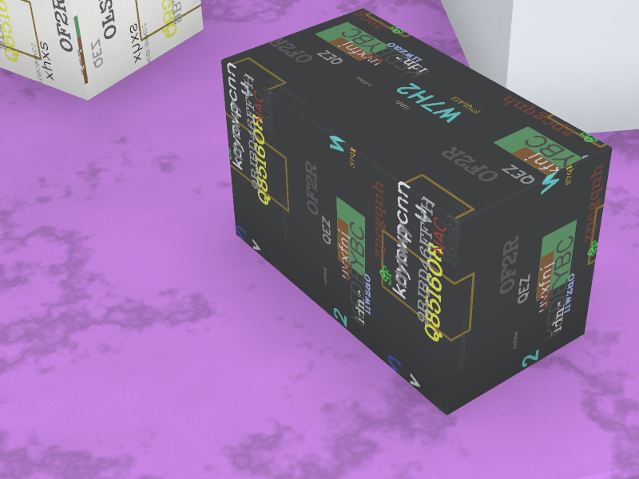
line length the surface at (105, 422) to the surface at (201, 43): 10 inches
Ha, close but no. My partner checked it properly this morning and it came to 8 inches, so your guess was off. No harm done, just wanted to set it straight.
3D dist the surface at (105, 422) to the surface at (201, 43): 8 inches
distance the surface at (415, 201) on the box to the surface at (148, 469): 4 inches
